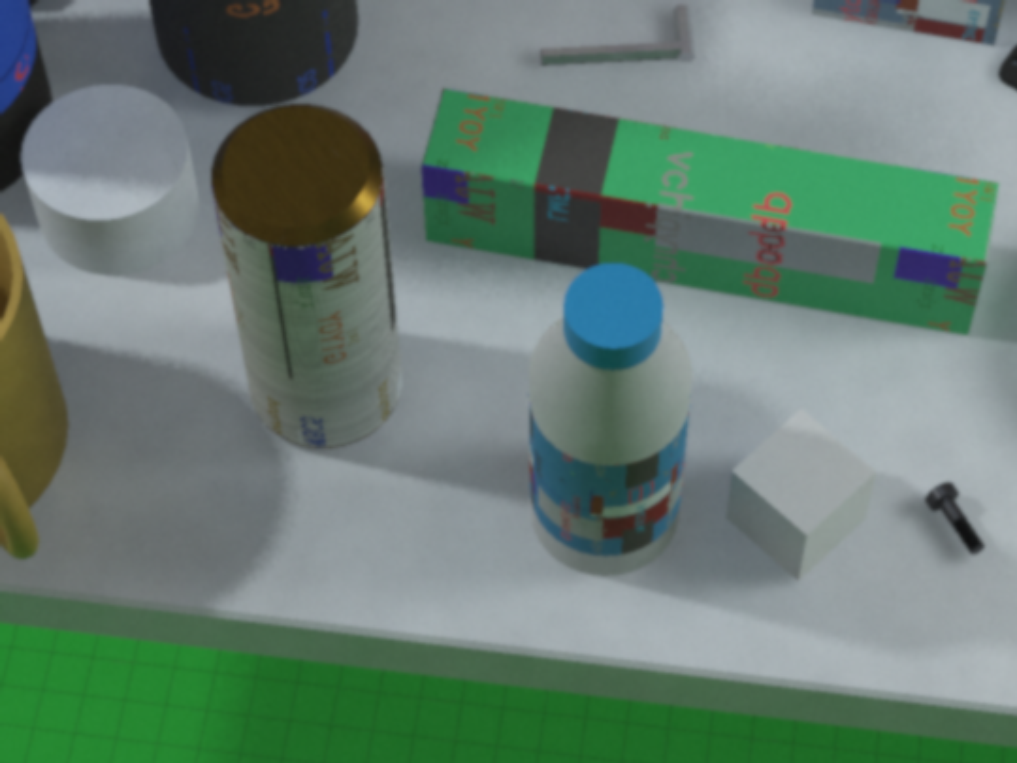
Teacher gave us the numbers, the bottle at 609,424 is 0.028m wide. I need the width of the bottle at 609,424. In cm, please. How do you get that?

Real size = 2.8 cm (from the question)
Answer: 2.8 cm
